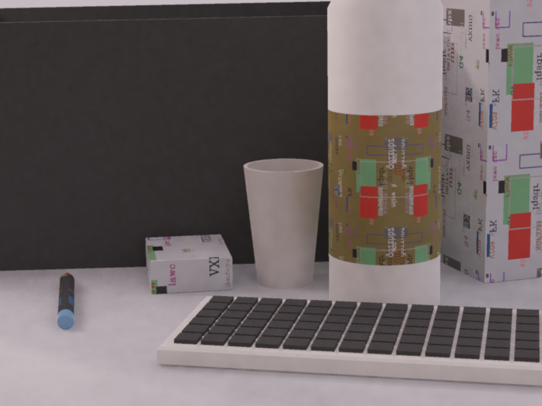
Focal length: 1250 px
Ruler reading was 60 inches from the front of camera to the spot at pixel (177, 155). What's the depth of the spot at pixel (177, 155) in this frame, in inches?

60 inches

